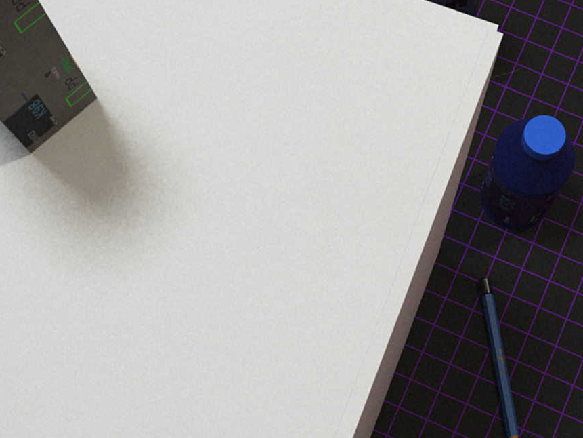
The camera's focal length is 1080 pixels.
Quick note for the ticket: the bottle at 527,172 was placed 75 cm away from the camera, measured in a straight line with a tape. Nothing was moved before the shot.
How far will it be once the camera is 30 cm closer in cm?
That comes to 45 cm.
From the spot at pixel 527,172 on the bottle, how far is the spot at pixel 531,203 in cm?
4 cm
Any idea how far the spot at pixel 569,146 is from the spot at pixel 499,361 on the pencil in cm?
Straight line: 17.5 cm.
